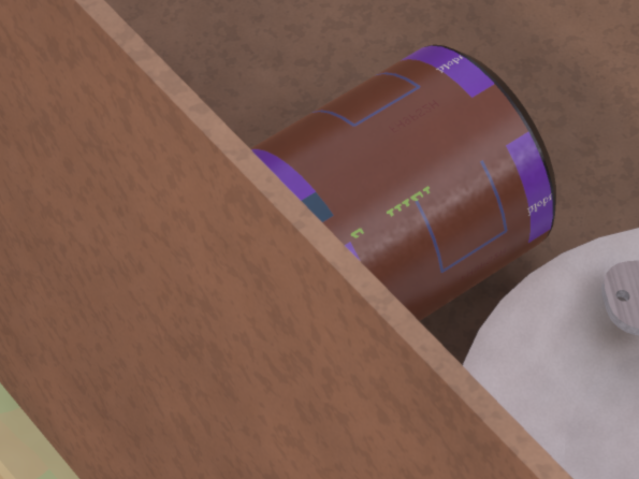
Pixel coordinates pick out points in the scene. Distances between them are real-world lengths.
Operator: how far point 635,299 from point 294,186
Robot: roughly 10.4 cm
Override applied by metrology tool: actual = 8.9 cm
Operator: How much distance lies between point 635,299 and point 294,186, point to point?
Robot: 8.9 cm
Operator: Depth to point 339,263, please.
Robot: roughly 37.2 cm
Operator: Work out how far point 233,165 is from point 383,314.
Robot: roughly 3.8 cm
